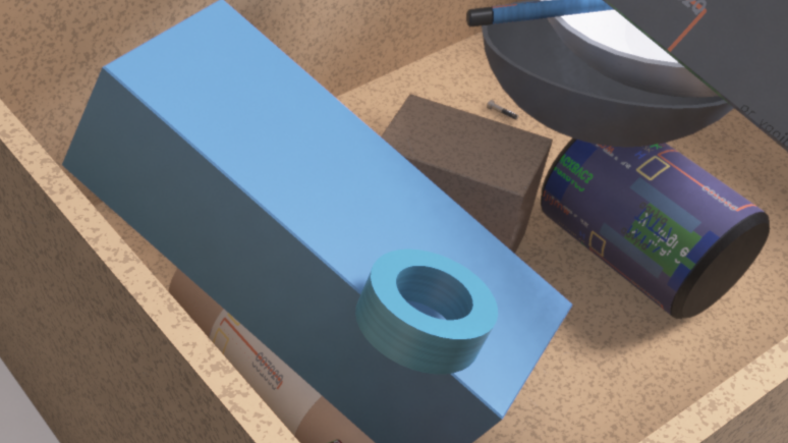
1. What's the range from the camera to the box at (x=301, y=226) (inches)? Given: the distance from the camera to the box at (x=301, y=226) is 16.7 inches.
16.7 inches
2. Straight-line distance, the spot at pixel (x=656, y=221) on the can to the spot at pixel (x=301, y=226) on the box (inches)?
9.4 inches
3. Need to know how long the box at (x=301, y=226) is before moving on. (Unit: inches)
8.6 inches
